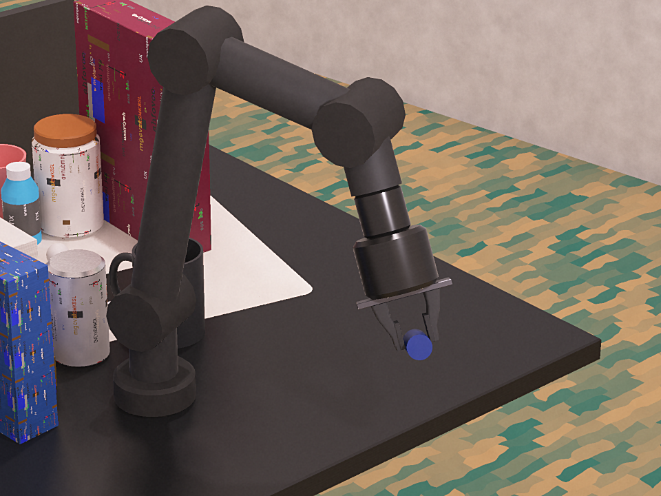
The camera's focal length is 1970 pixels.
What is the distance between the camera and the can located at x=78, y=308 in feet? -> Approximately 7.2 ft.
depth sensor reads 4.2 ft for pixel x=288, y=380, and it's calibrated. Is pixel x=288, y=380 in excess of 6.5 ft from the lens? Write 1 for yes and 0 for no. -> 0
